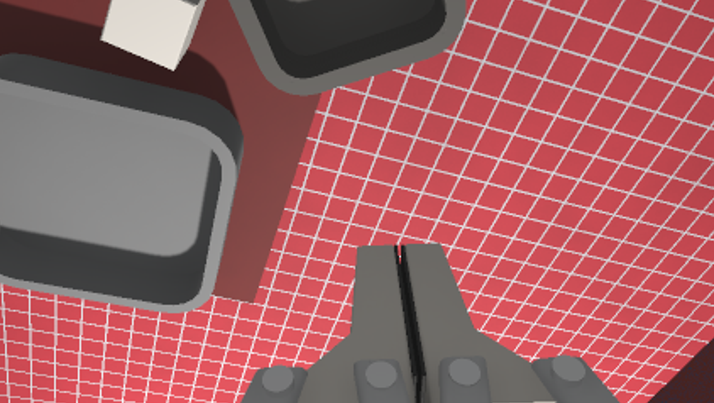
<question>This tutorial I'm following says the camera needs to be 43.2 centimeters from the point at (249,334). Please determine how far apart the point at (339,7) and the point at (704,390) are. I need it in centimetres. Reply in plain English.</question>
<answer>About 213.3 cm, straight-line.</answer>
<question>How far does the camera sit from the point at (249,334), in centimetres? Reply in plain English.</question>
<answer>Roughly 34.3 cm from the viewpoint.</answer>
